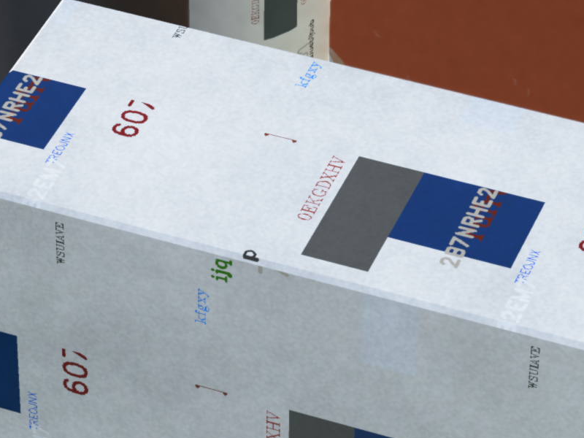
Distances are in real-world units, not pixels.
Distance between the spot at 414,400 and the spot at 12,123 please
About 8.2 cm
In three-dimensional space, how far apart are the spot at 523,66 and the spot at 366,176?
About 191.7 cm
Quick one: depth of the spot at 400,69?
About 249.2 cm
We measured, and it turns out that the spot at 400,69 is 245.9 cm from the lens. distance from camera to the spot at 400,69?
245.9 cm
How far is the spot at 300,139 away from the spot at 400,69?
About 187.6 cm
